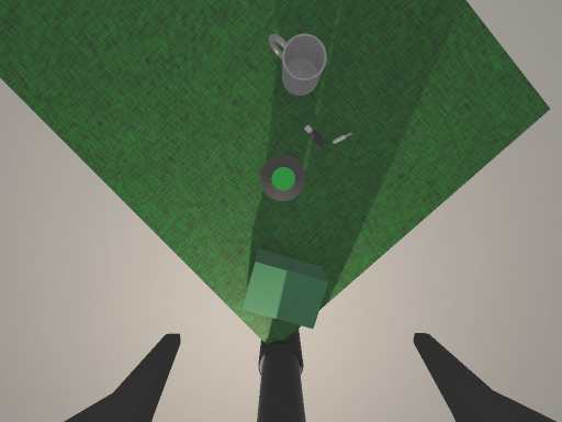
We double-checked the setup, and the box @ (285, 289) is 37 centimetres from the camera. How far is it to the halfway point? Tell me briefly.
That would be 18.5 centimetres.

